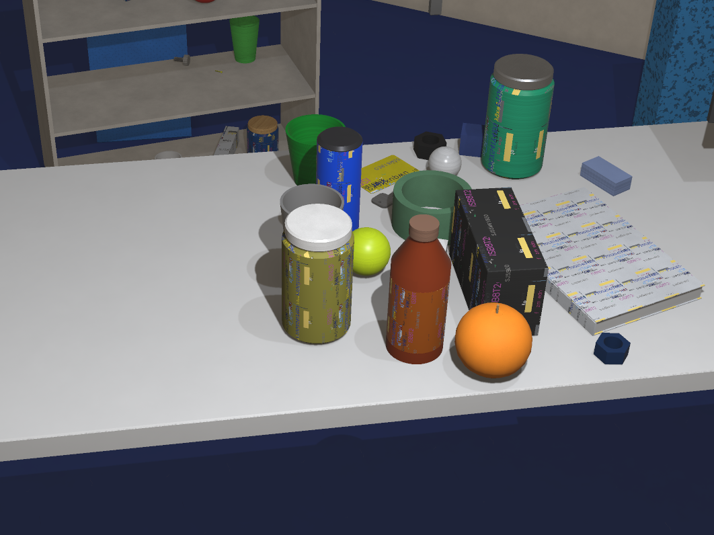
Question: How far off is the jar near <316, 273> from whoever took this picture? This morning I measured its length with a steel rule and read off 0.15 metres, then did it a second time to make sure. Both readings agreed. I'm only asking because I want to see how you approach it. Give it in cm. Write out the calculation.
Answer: True size = 15.0 cm (your figure)
Endpoints: (318, 203), (318, 343)
Size in the image = 343 - 203 = 140 px
Focal length: about 1210 px
Distance = focal length * true size / size in the image = 1210 * 15.0 / 140 = 129.6 cm
